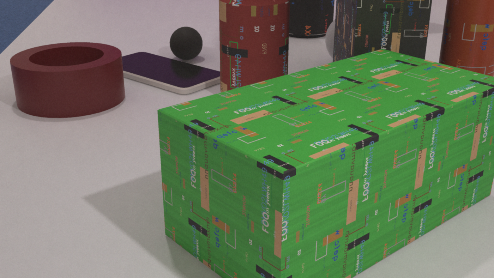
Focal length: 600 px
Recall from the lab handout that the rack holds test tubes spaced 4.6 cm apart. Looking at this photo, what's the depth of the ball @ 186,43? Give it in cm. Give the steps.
Physical span ~ 4.1 cm
Edge pixels: (169, 43), (202, 43)
Apparent span = 202 - 169 = 33 px
Distance = focal length * physical span / apparent span = 600 * 4.1 / 33 = 74.5 cm
